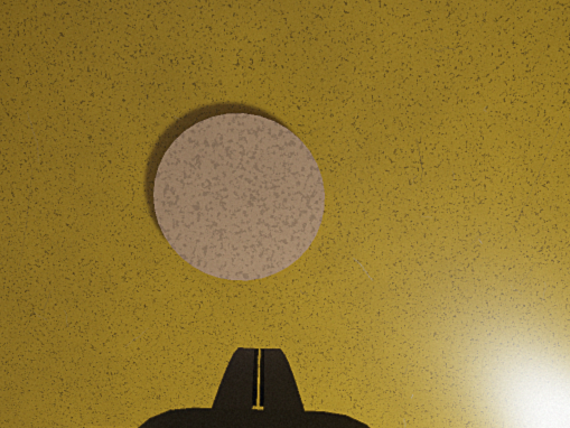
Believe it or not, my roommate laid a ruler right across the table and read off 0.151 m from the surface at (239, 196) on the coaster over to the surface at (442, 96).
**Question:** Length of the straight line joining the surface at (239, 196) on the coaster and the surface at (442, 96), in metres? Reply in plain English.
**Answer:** Using the given value, 0.151 meters.

